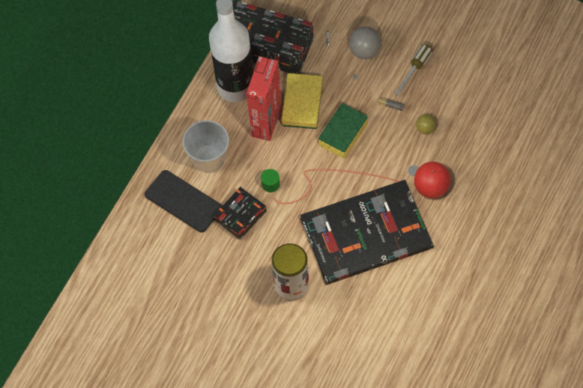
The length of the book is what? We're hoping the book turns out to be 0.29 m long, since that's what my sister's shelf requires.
It comes to about 0.22 m.
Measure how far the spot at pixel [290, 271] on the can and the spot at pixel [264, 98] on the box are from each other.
It comes to 0.34 m.
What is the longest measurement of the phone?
0.14 m end to end.
